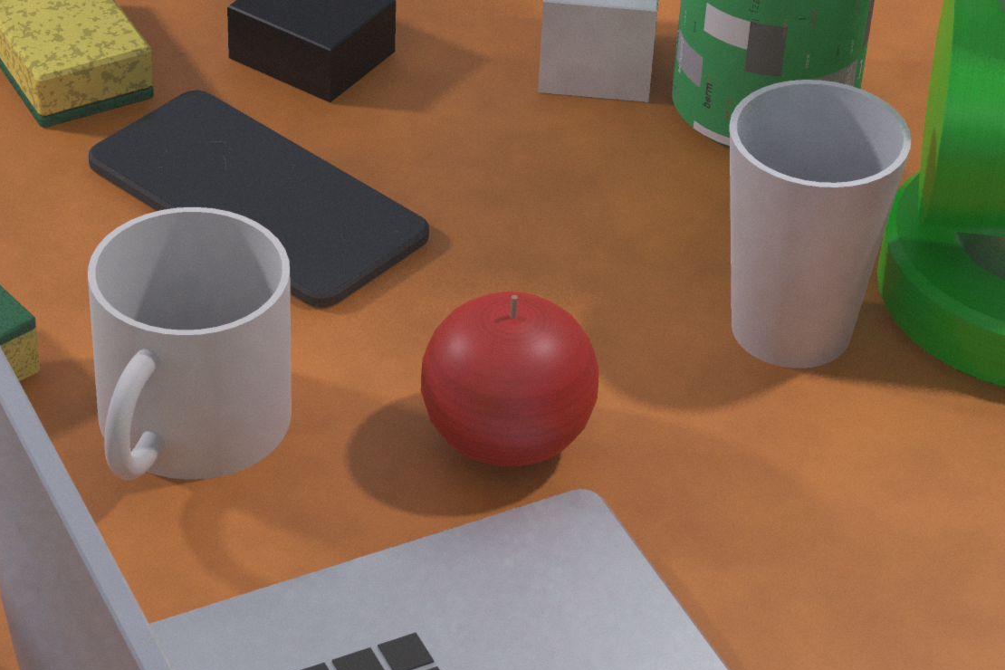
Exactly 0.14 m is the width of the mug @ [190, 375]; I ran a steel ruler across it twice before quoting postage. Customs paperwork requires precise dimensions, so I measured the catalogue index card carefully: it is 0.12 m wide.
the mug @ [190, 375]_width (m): 0.14
